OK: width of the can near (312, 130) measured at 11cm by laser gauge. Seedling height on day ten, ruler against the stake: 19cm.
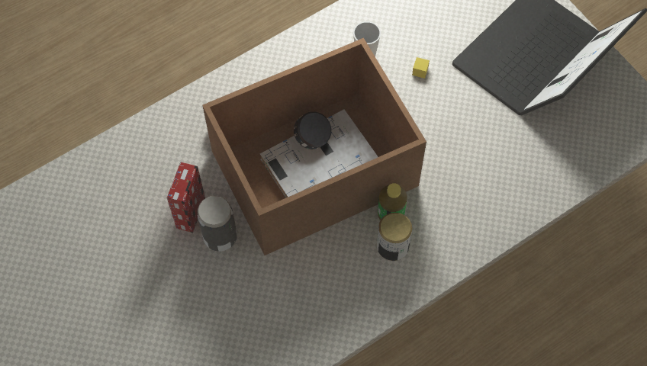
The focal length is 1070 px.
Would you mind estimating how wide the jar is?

9cm

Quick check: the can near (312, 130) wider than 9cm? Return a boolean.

True

